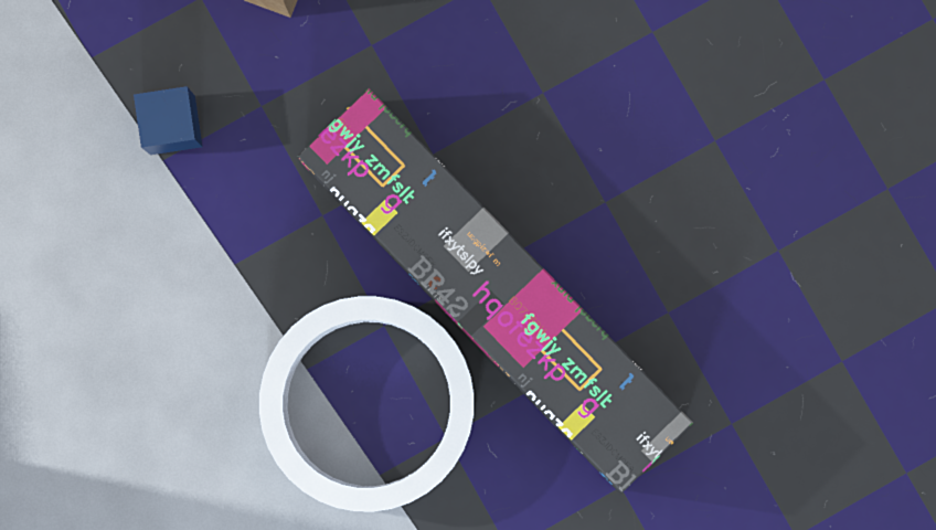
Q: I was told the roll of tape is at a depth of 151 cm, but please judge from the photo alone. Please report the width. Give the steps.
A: Distance from the camera: about 81.9 cm
Edge pixels: (259, 404), (472, 404)
Size in pixels = 472 - 259 = 213 px
Focal length: about 1810 px
True size = distance from the camera * size in pixels / focal length = 81.9 * 213 / 1810 = 9.6 cm
